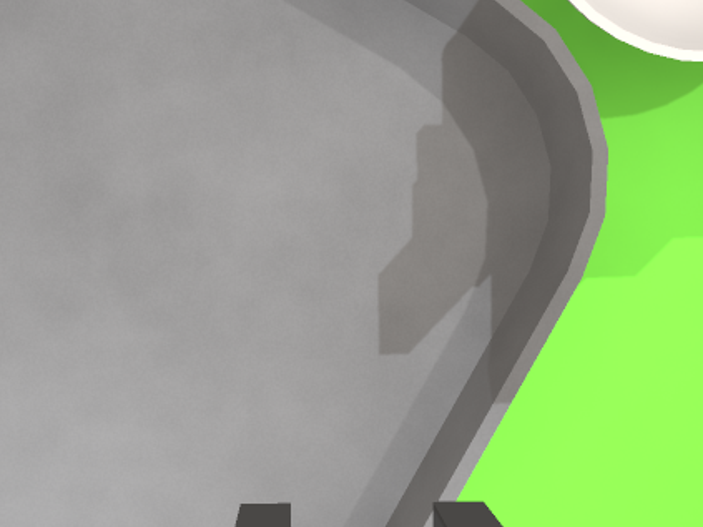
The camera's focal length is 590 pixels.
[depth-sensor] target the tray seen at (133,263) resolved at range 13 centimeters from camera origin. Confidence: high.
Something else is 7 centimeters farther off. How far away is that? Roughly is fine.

Going by the figure you gave, it's 20 centimeters.

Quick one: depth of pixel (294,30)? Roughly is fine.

The depth is 14 centimeters.

